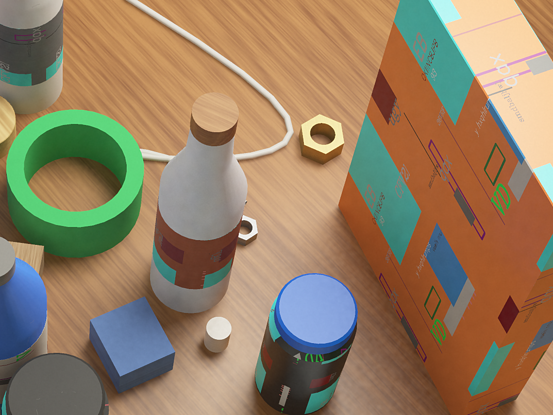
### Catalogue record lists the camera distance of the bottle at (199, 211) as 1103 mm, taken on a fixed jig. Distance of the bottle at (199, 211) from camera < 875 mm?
No.

